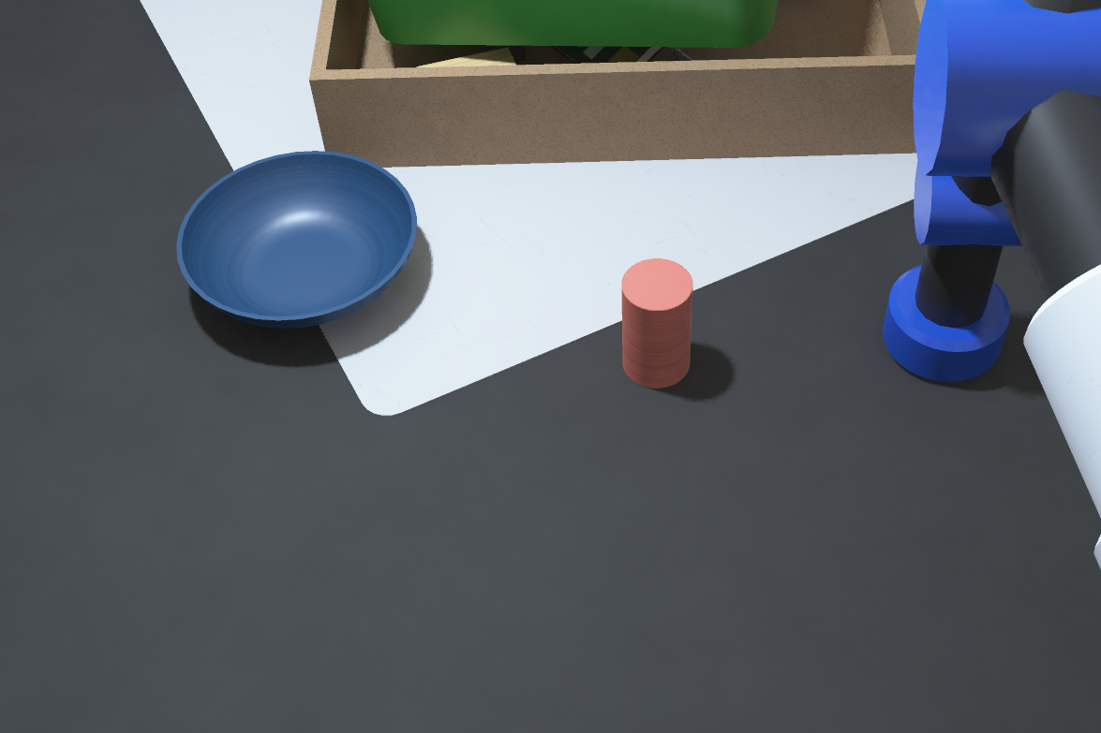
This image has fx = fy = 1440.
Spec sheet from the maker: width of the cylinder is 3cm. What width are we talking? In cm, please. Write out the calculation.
Actual size: about 3.0 cm (as stated)
Answer: 3.0 cm
